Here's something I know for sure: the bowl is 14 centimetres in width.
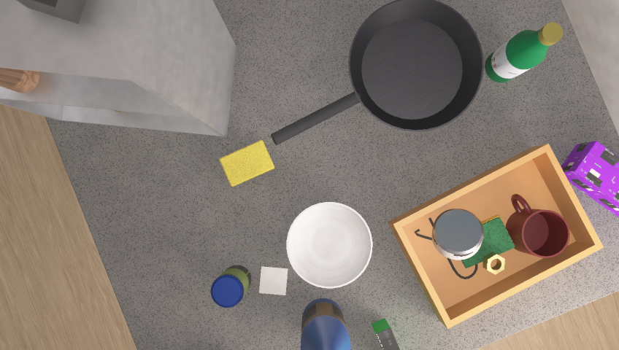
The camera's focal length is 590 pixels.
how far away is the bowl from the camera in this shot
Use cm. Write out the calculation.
True span: about 14.0 cm (as stated)
Edge pixels: (286, 245), (371, 245)
Span in pixels = 371 - 286 = 85 px
Depth = focal length * true span / span in pixels = 590 * 14.0 / 85 = 97.2 cm
